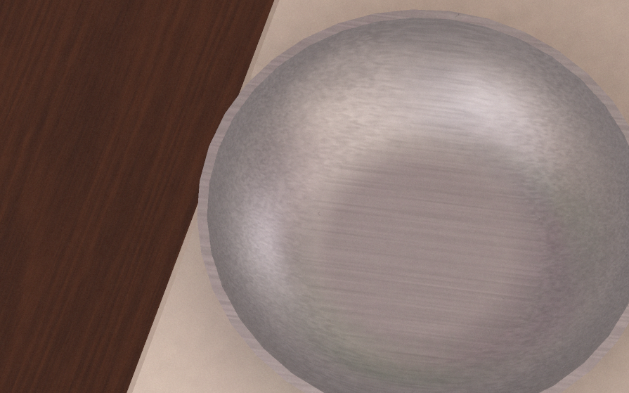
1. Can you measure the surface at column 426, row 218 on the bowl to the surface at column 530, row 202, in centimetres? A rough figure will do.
3 centimeters
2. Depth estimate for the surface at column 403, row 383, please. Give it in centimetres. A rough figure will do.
About 65 centimeters from the camera.
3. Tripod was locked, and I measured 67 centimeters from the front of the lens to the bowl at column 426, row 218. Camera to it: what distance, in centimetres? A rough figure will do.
It's 67 centimeters away.
